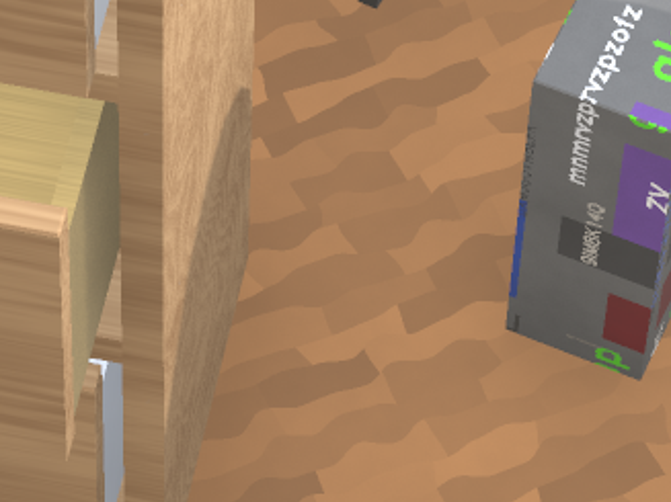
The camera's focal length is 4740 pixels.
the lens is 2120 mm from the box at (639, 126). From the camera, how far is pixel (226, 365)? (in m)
The camera is 2.28 m from pixel (226, 365).
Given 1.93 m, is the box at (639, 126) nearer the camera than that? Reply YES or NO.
NO
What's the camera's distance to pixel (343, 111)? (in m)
2.37 m from the camera.
